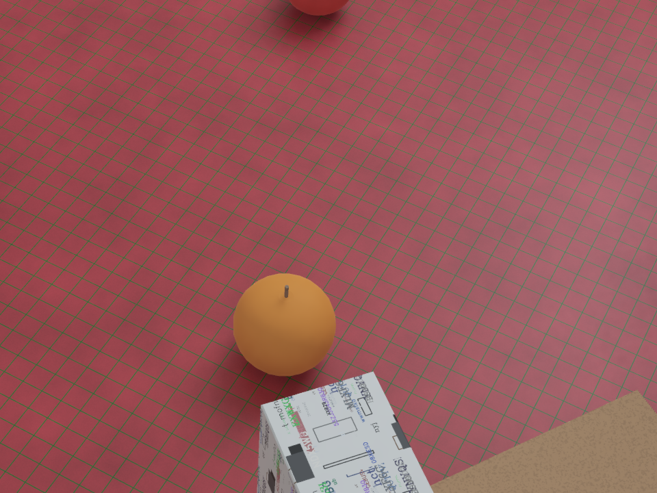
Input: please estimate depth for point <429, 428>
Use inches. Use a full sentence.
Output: The z-distance from the camera to point <429, 428> is 33.8in.
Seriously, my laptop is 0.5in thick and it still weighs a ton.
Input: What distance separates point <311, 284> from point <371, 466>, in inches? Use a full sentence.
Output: A straight line from point <311, 284> to point <371, 466> would be 8.9in long.
